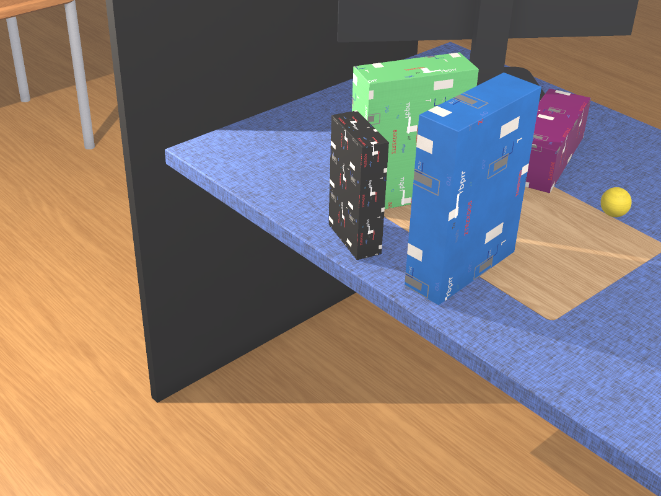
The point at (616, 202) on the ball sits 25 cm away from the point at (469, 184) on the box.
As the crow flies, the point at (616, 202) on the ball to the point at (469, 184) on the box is 25 cm.
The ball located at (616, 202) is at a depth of 102.6 cm.
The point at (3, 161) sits 203.3 cm from the camera.
